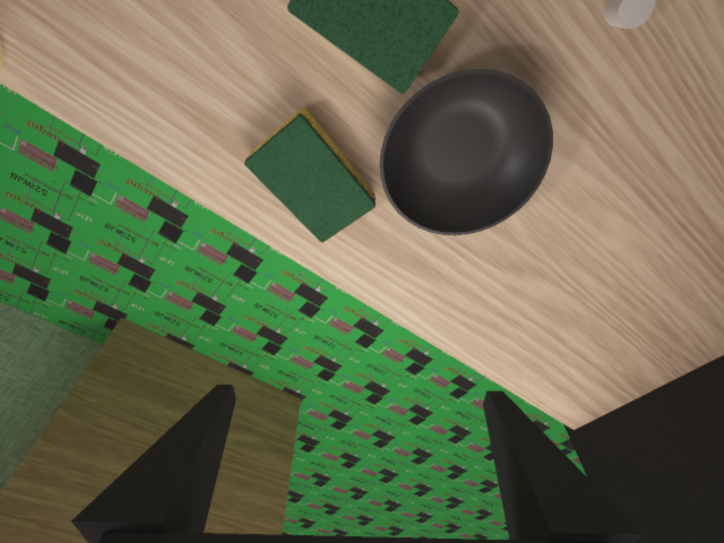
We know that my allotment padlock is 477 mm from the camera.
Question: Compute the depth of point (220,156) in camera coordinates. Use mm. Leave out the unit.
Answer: 352

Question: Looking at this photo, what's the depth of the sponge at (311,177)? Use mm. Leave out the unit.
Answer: 338

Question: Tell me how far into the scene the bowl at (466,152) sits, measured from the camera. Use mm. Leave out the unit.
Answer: 346

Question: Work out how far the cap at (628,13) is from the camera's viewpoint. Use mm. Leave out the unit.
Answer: 272

